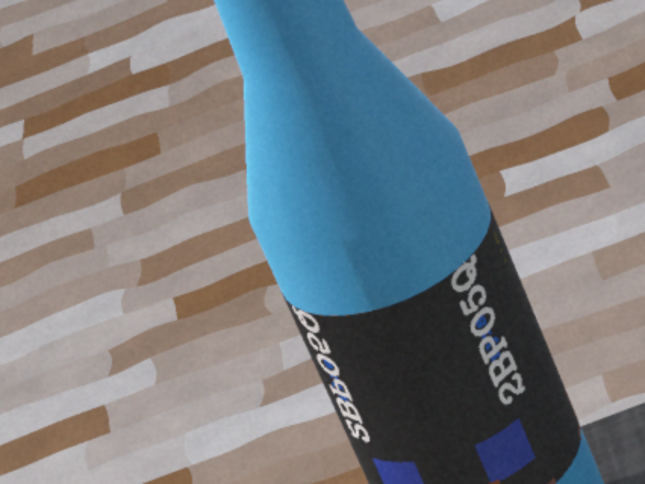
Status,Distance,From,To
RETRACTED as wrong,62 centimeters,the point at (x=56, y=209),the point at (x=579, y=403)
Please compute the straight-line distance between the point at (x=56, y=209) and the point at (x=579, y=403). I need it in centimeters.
About 71 centimeters, straight-line.
